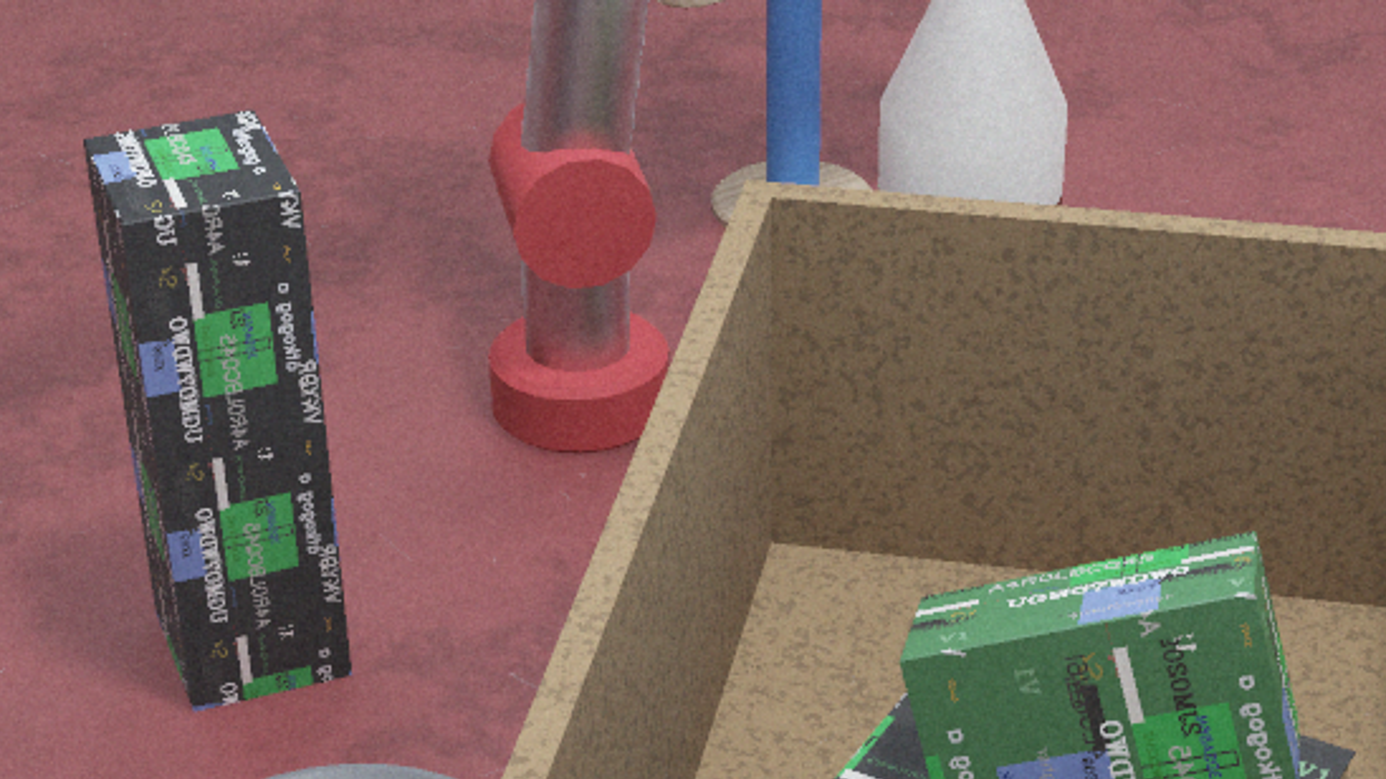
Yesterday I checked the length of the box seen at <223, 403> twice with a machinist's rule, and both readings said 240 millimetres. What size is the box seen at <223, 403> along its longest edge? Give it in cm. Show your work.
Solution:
True span = 24.0 cm, as given
There's nothing to calculate: the length is 24.0 cm.
